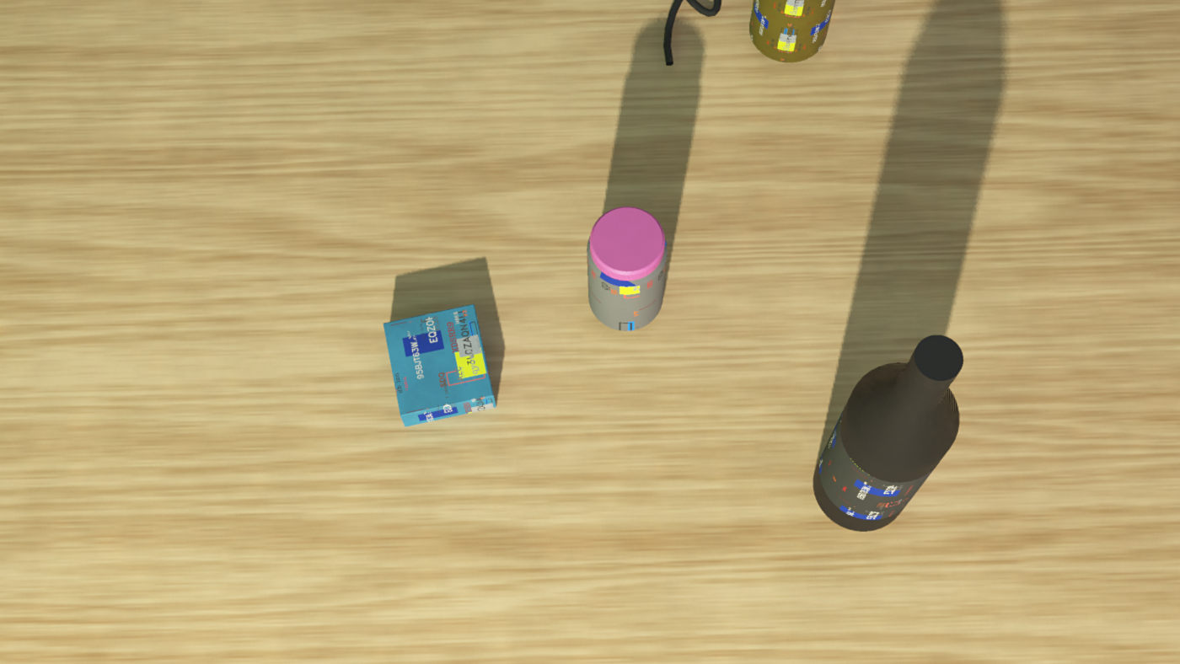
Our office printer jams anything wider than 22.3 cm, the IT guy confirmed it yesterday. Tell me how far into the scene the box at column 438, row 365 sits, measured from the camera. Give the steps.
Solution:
Actual size: about 7.5 cm
Edges: (393, 375), (485, 355)
Size in pixels = sqrt((485 - 393)^2 + (375 - 355)^2) = 94 px
Focal length: about 1480 px
Depth = focal length * actual size / size in pixels = 1480 * 7.5 / 94 = 118.1 cm
